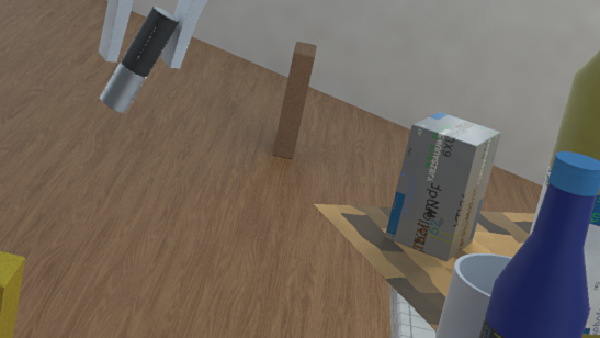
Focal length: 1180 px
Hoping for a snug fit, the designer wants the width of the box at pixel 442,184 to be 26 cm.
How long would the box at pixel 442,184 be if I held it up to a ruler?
13.5 cm
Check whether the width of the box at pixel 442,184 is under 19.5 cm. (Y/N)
Y
